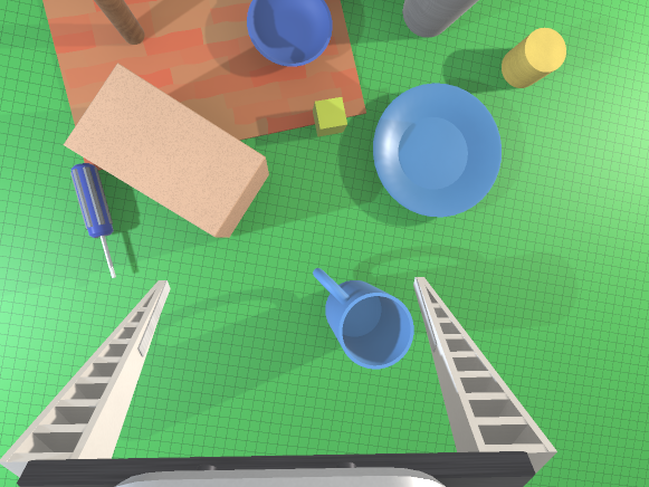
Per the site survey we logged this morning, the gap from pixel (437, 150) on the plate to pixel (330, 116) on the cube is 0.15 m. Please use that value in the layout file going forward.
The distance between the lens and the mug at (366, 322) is 0.48 m.
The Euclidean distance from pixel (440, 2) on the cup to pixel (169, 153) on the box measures 0.33 m.
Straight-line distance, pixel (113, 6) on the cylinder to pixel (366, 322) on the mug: 0.44 m.
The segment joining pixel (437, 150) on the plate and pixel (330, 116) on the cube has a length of 0.15 m.
